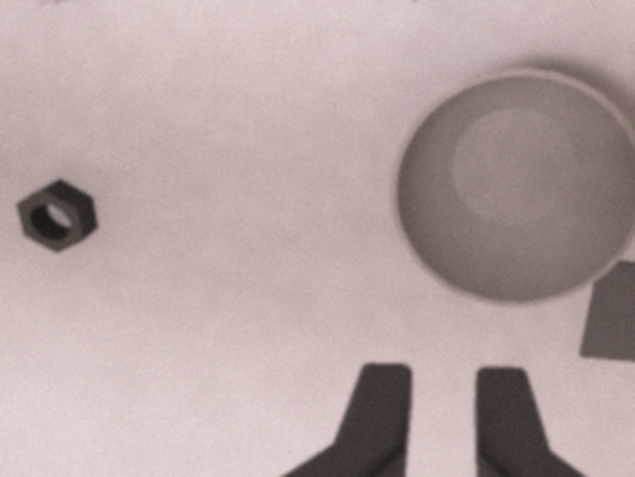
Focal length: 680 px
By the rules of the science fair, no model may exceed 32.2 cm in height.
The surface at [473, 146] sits 33.4 cm from the camera.
